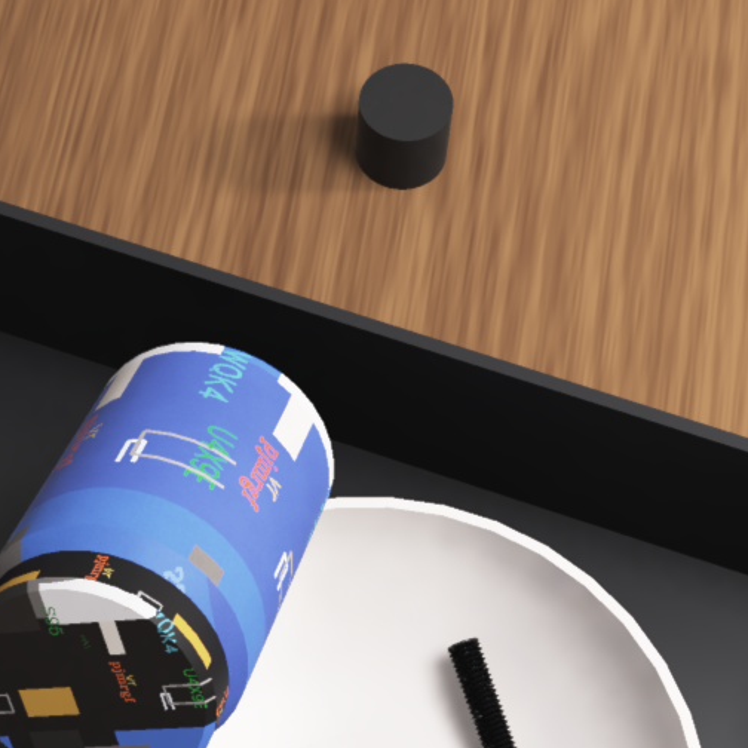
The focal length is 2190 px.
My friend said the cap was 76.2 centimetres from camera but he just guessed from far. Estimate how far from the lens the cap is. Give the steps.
True span ≈ 3.0 cm
Opposite edges: (358, 120), (449, 132)
Apparent span = √((449 − 358)² + (132 − 120)²) = 92 px
Distance from the camera = focal length × true span / apparent span = 2190 × 3.0 / 92 = 71.4 cm
